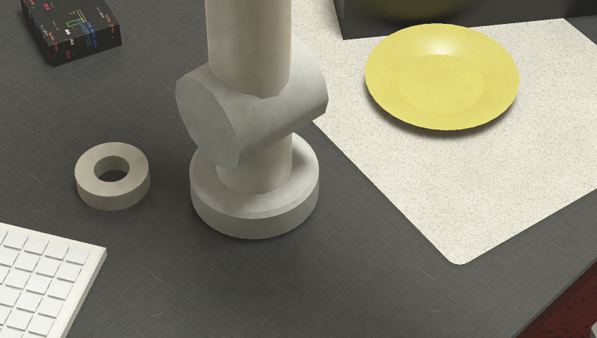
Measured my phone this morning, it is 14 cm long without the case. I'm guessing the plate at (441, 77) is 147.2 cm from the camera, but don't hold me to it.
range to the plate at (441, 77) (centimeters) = 132.2
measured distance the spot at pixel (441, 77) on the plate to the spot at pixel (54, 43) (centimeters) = 37.3
